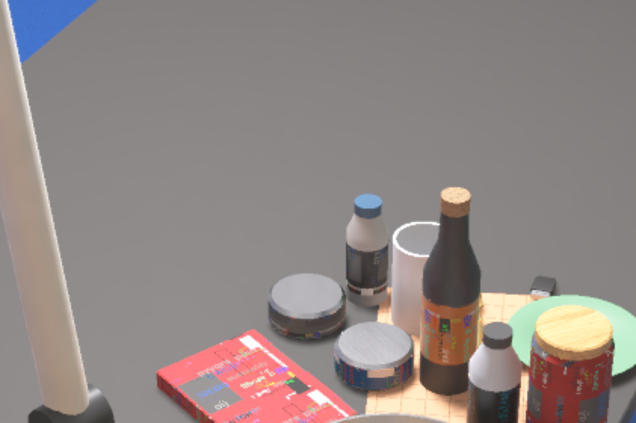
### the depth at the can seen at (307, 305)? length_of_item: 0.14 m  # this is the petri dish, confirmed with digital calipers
2.28 m.

